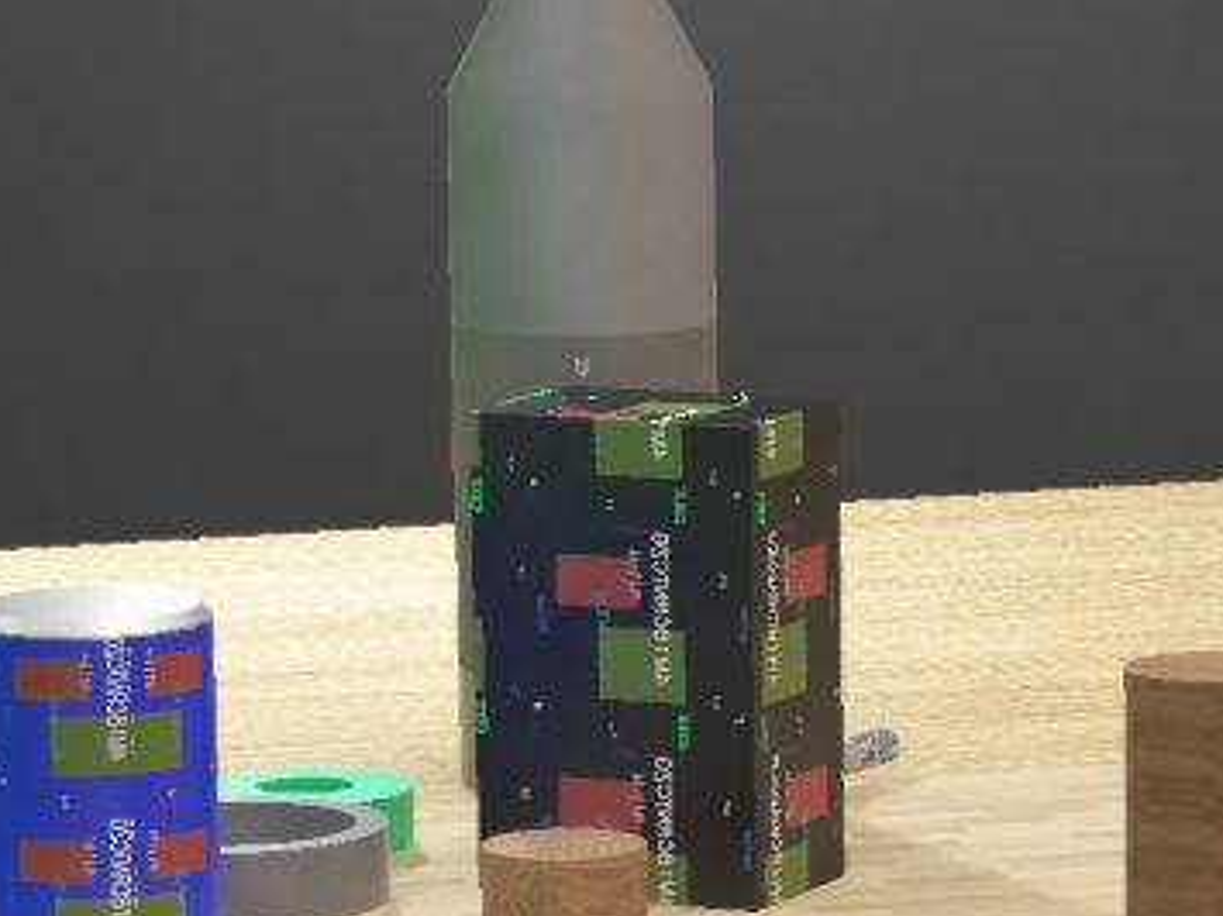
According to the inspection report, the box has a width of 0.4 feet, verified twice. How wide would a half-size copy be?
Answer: 0.2 feet
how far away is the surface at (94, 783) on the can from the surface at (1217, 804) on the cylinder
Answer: around 1.2 feet
